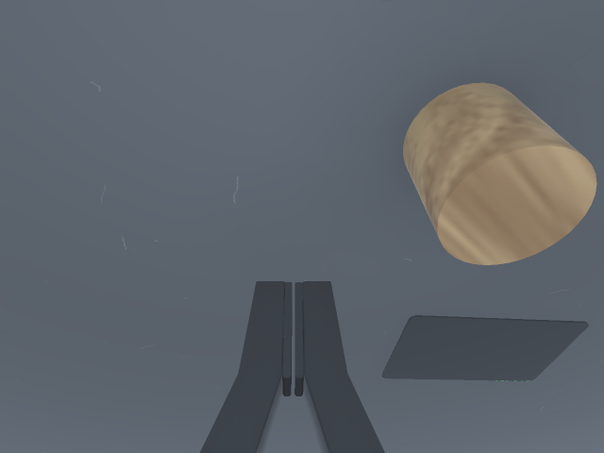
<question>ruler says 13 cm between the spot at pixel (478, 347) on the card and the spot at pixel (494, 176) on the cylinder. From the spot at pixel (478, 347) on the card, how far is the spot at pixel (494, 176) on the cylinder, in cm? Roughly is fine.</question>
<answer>13 cm</answer>
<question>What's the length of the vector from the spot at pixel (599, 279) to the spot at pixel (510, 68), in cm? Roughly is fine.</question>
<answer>11 cm</answer>
